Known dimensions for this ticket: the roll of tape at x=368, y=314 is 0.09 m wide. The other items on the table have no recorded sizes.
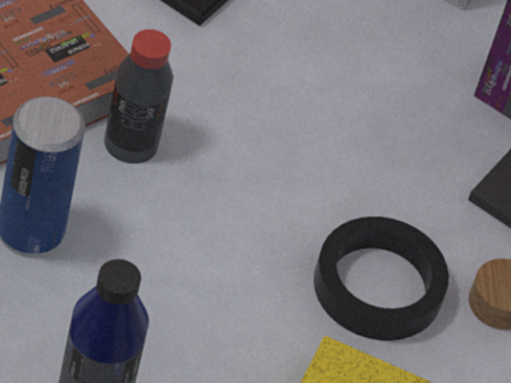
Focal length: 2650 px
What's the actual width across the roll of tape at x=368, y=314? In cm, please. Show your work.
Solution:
Actual span ~ 9.0 cm (your figure)
No estimate is needed, so the answer is 9.0 cm.
